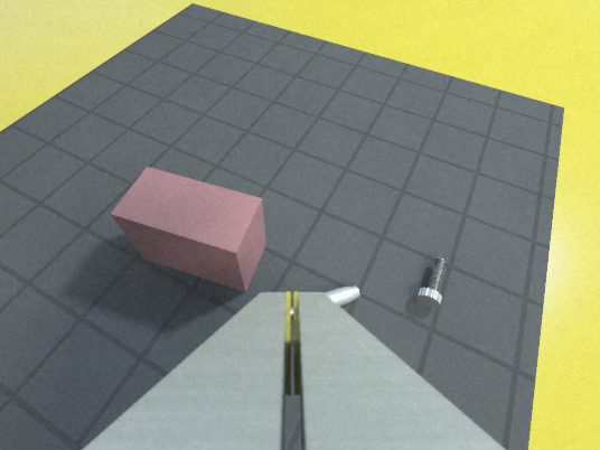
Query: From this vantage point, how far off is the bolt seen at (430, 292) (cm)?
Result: 17.5 cm
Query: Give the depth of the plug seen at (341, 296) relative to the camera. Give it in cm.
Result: 17.5 cm
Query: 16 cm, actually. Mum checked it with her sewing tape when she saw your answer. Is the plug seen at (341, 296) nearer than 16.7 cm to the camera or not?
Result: yes
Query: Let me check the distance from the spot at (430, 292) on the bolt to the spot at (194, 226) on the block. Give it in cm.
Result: 11.1 cm
